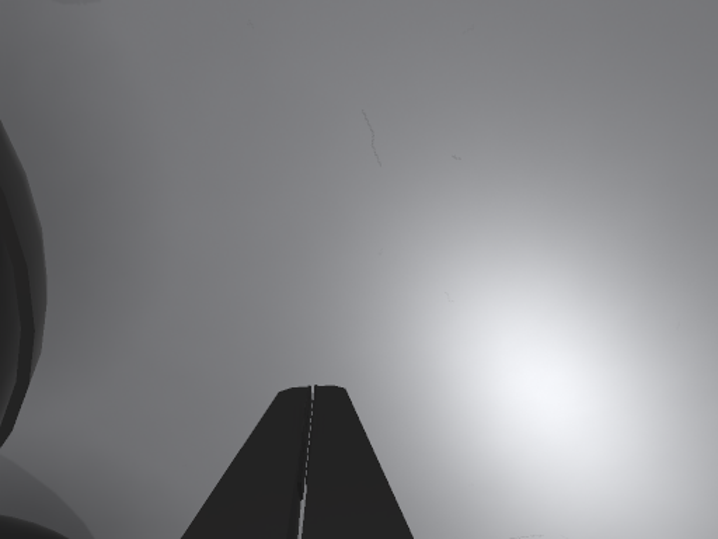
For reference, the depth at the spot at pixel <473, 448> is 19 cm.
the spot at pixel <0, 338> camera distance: 13.6 cm
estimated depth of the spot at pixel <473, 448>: 19 cm
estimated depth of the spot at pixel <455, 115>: 13.7 cm
